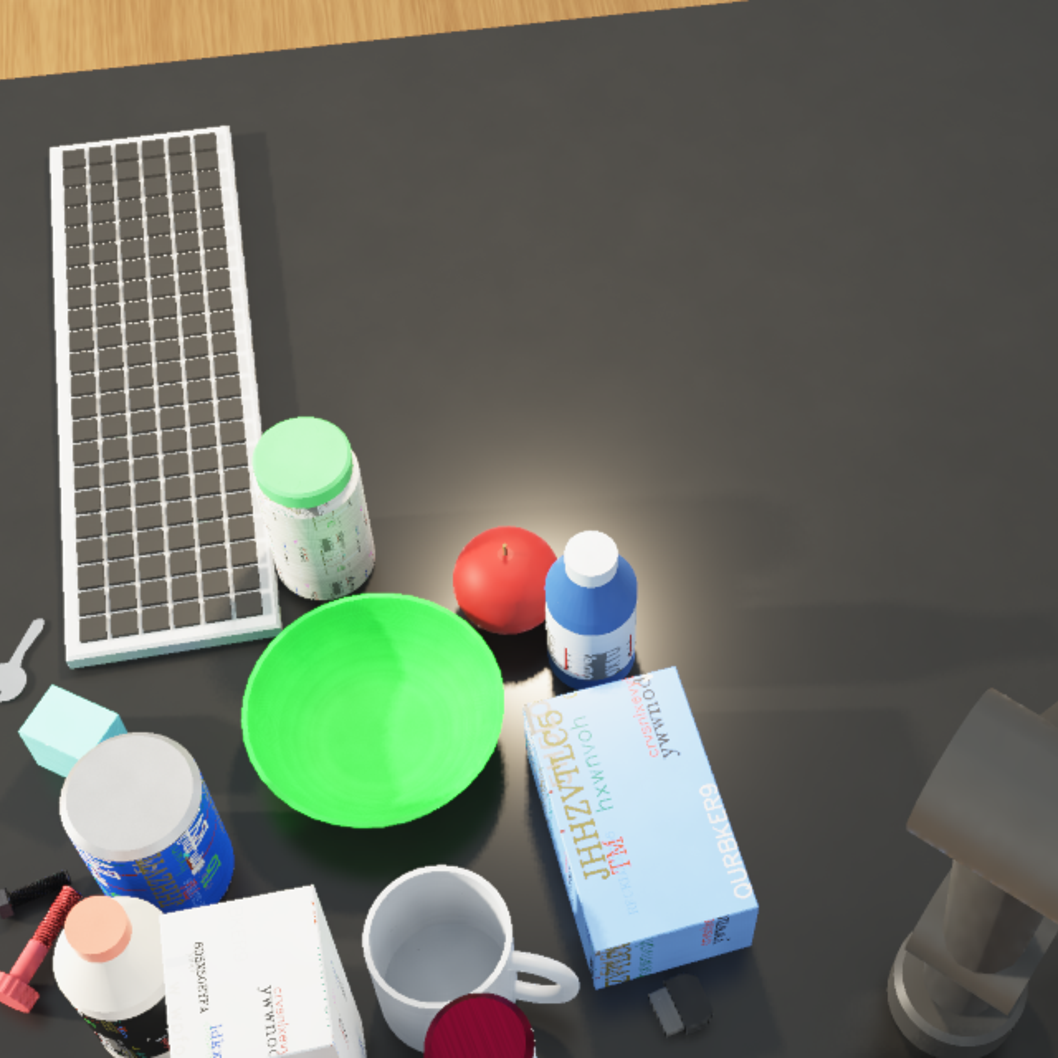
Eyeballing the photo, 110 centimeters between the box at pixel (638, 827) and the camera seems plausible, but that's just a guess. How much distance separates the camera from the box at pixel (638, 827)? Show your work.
Real size ≈ 16.3 cm
Edges: (601, 685), (681, 963)
Size in the image = √((681 - 601)² + (963 - 685)²) = 289 px
Focal length ≈ 1820 px
Distance = focal length · real size / size in the image = 1820 · 16.3 / 289 = 102.7 cm
